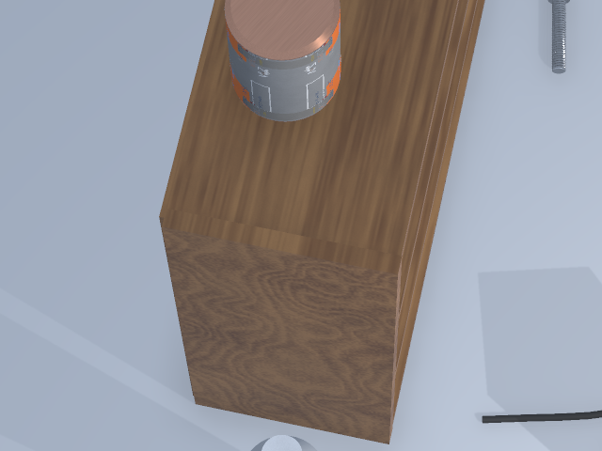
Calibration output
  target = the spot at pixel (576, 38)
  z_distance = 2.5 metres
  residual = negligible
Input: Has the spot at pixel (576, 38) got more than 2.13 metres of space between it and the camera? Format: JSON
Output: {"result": true}
